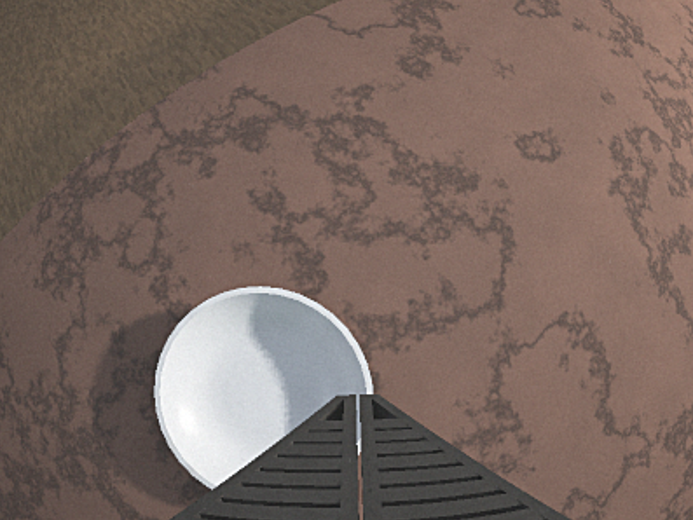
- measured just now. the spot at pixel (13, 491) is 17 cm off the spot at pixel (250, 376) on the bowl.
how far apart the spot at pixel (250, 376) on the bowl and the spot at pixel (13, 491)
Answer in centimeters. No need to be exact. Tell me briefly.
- It's 17 cm.
